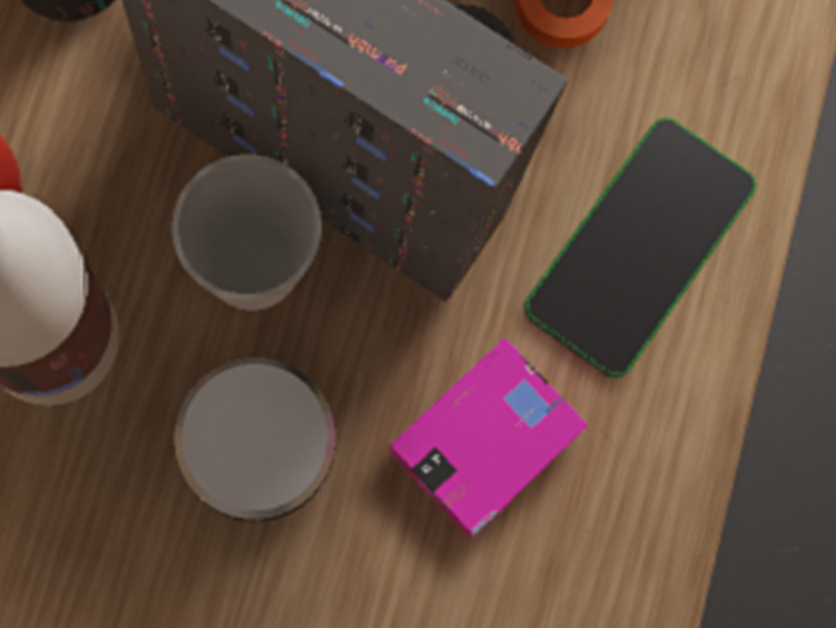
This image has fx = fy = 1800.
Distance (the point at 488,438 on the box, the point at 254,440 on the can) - 4.9 inches.
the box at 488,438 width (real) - 3.4 inches.
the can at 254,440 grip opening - 3.2 inches.
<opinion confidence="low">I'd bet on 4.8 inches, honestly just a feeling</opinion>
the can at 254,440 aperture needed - 3.2 inches.
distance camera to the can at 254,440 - 37.4 inches.
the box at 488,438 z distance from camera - 37.8 inches.
